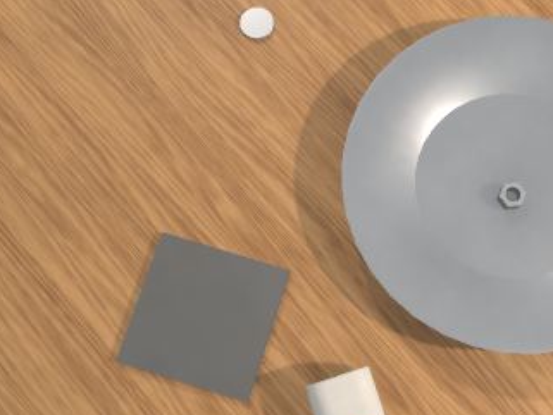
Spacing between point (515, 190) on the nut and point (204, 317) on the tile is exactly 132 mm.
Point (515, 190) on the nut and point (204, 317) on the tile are 132 mm apart.
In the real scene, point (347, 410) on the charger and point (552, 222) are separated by 109 mm, point to point.
